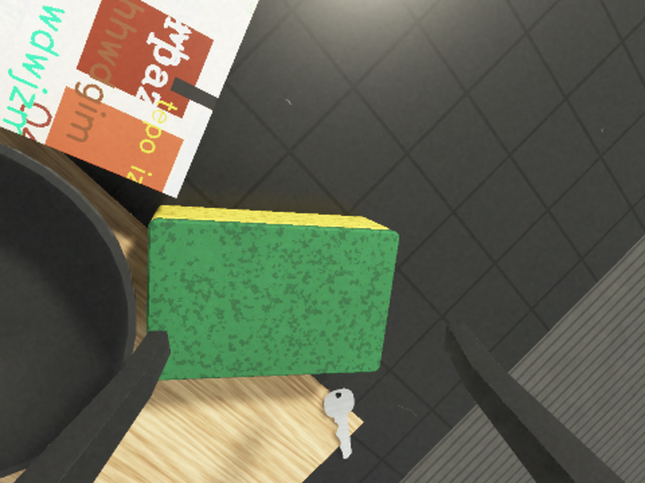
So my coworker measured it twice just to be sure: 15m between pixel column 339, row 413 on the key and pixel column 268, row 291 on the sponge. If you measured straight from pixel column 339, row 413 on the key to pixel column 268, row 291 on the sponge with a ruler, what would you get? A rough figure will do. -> About 0.11m, going by the photo. Is 15m a typo?
